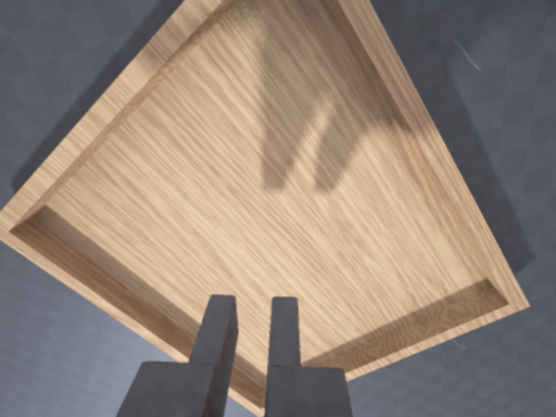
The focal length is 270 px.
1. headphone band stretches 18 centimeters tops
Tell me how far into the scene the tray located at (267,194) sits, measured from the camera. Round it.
approx. 12 centimeters
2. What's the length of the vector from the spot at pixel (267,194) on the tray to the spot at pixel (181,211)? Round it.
approx. 4 centimeters
